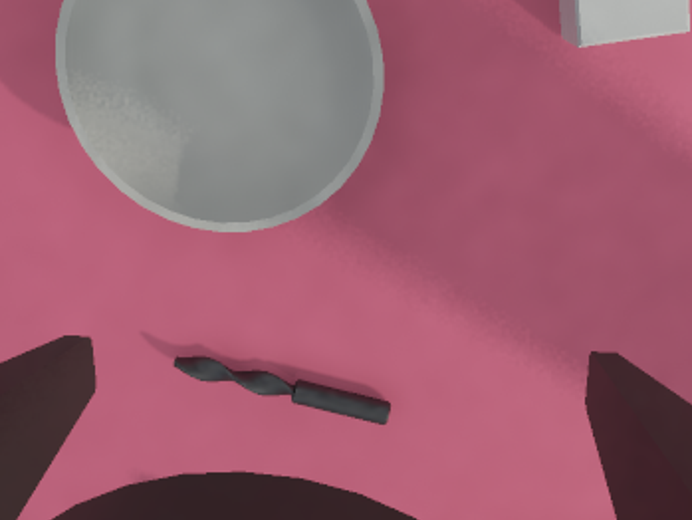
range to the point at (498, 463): 29cm
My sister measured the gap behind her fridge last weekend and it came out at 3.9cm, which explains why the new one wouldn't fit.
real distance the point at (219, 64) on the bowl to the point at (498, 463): 17cm
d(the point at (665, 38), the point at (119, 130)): 17cm
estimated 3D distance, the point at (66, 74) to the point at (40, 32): 3cm
